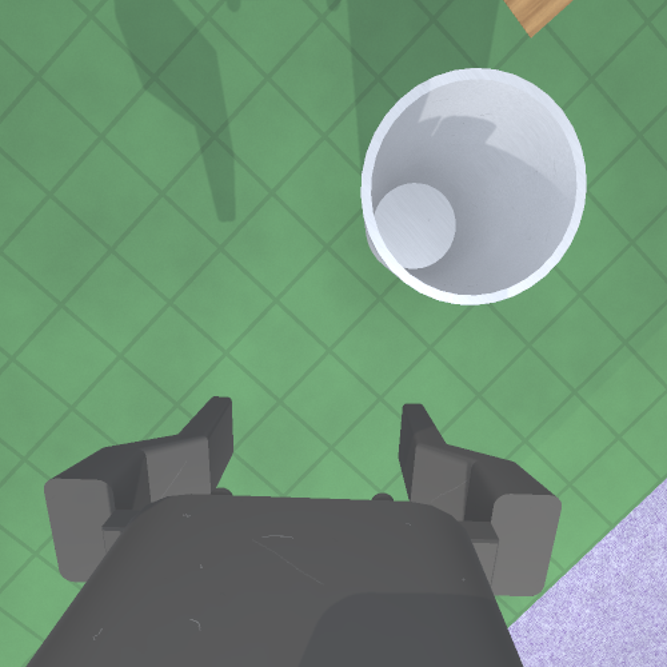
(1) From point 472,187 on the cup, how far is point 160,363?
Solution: Roughly 0.172 m in a straight line.
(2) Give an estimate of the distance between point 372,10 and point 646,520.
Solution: Around 1.483 m, point to point.
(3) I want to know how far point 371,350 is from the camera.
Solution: 0.194 m.
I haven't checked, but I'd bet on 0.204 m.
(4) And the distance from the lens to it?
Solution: Maybe 0.194 m.
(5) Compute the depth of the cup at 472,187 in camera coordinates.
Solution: About 0.157 m.
